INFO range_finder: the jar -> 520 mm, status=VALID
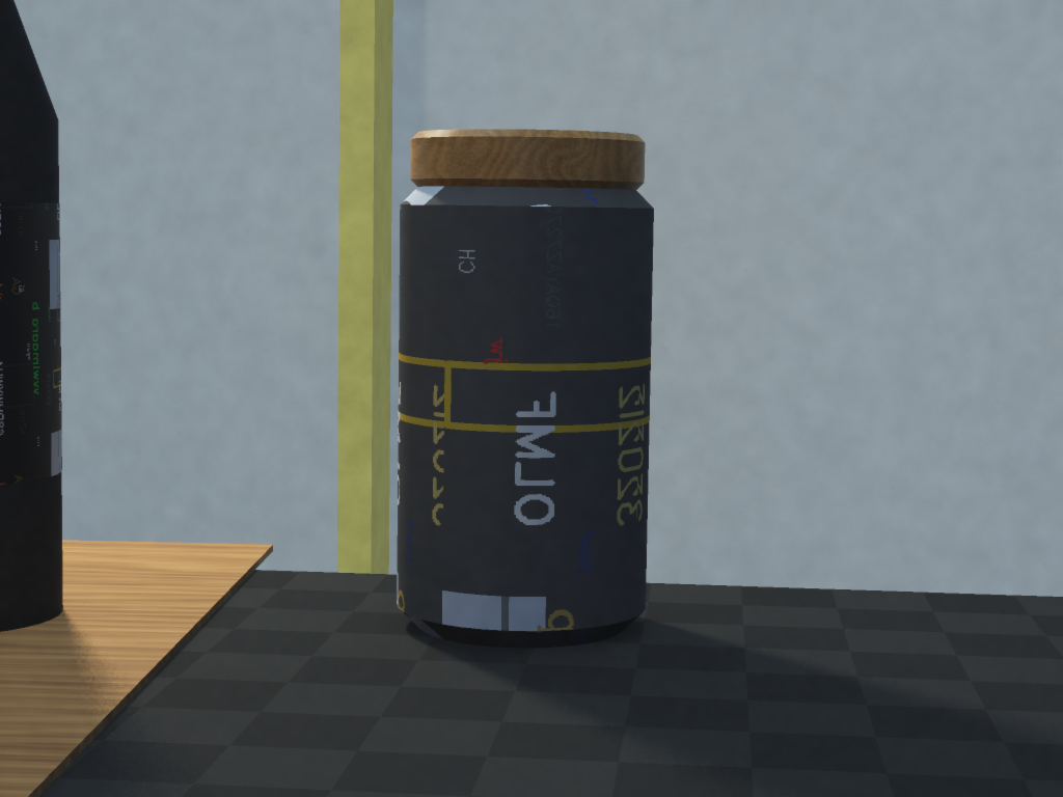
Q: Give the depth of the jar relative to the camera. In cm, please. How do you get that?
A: Depth = 52.0 cm, as given
No estimate is needed, so the answer is 52.0 cm.
